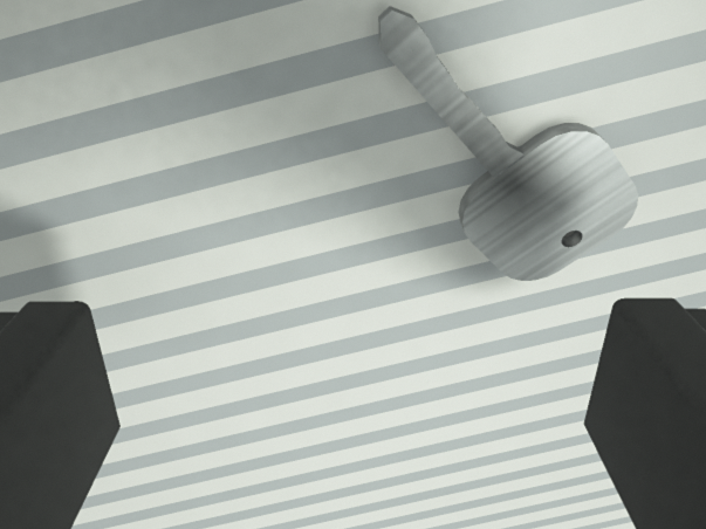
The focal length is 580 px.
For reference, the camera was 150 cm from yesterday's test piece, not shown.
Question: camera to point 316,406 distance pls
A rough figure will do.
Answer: 14 cm from the camera.

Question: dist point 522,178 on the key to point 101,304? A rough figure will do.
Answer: Straight line: 8 cm.

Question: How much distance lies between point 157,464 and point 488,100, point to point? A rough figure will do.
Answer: Just about 12 cm.

